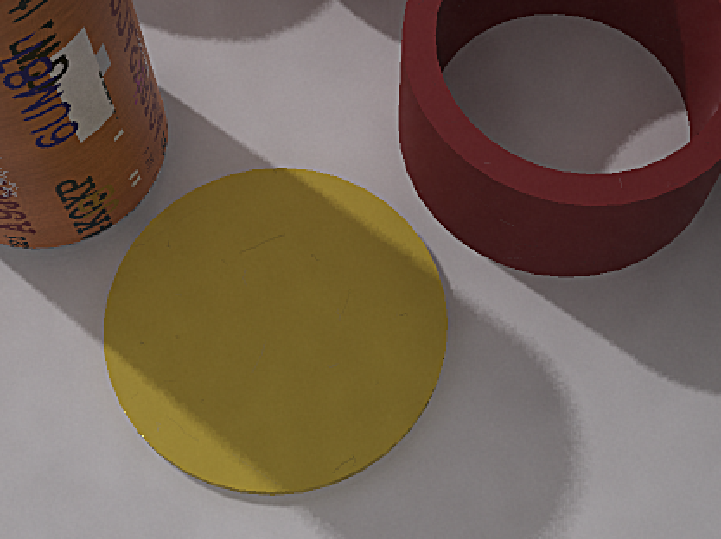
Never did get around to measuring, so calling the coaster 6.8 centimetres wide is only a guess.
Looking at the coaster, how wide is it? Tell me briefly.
Probably around 9 centimetres.

